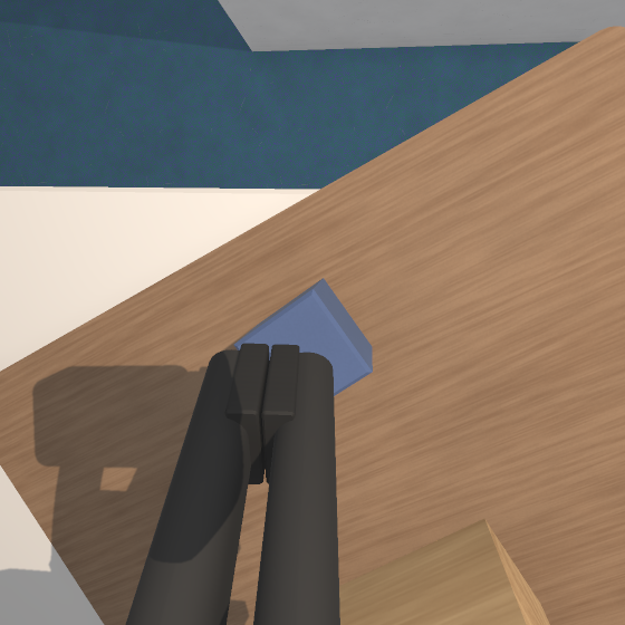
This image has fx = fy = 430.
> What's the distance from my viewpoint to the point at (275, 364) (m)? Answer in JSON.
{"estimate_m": 0.097}
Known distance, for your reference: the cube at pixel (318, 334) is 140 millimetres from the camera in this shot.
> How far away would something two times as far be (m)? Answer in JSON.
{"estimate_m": 0.28}
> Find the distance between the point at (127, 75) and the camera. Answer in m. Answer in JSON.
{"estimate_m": 0.959}
